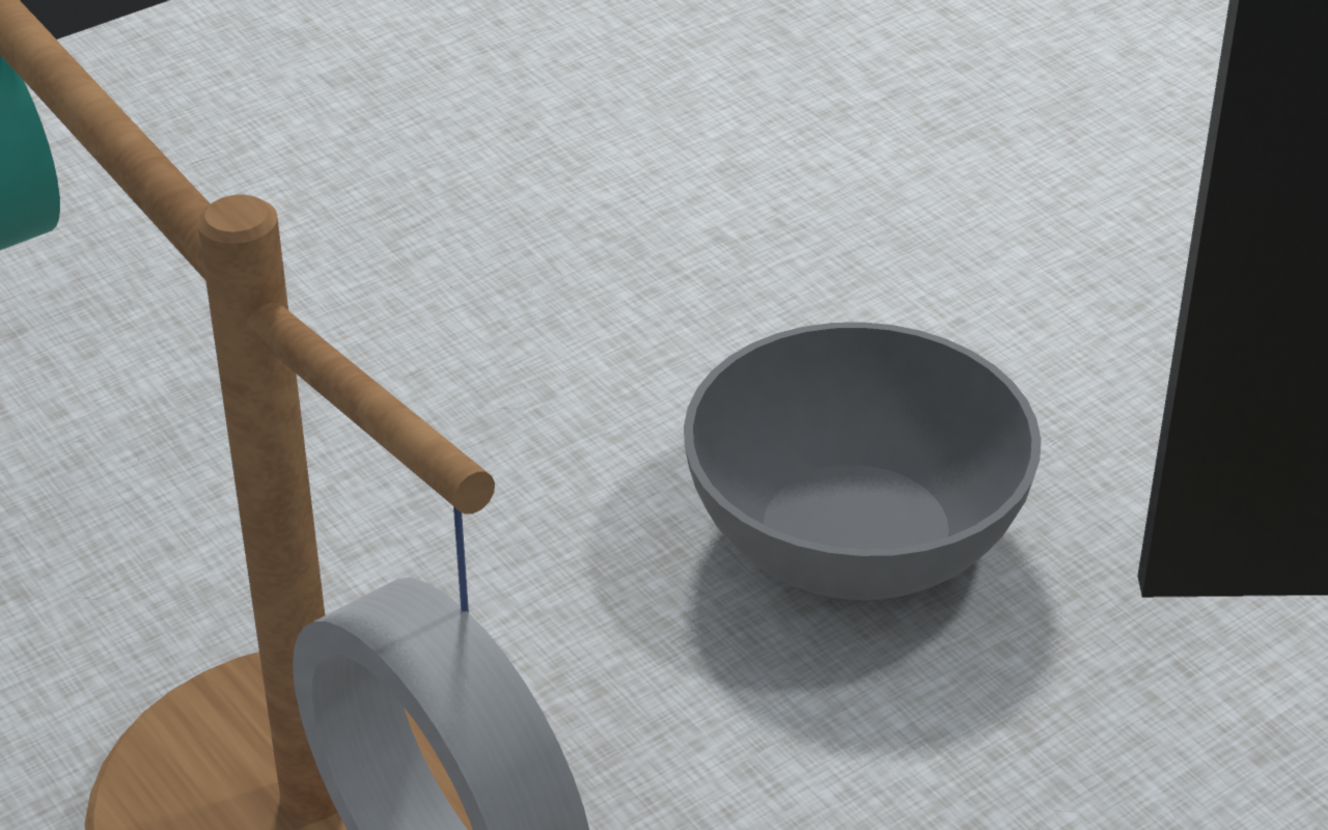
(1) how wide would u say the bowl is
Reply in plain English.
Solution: The width across the bowl works out to 11.1 centimetres.
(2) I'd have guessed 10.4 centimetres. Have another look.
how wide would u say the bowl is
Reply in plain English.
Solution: The physical width of the bowl comes out to 11.1 centimetres.
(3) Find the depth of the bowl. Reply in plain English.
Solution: The z-distance from the camera to the bowl is 89.2 centimetres.
